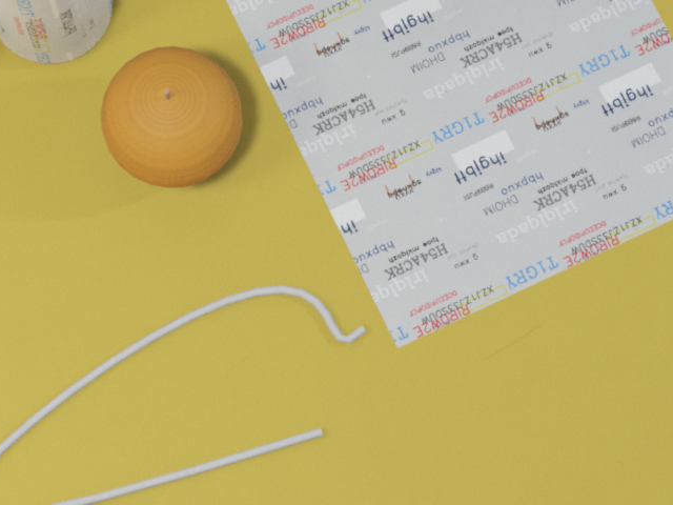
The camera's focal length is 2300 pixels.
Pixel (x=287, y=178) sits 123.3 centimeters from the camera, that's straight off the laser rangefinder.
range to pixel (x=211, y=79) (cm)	118.2
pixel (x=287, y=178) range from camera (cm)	123.3
